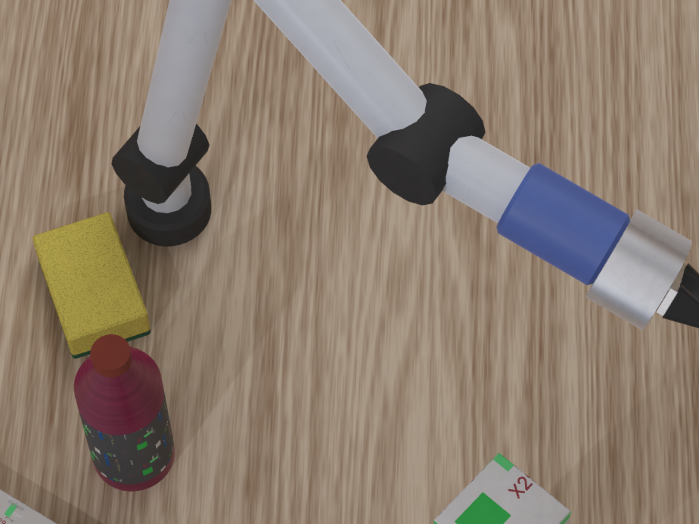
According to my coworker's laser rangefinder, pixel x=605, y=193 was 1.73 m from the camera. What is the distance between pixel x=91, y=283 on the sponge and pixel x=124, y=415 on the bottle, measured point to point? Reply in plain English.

It comes to 0.18 m.

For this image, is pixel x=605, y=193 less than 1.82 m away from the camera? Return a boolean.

true

